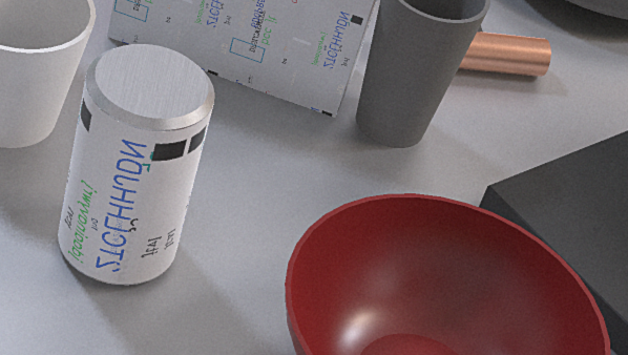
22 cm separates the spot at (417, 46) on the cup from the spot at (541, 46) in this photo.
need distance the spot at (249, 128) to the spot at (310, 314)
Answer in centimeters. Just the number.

22.8

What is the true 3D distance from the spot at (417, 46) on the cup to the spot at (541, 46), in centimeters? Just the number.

22

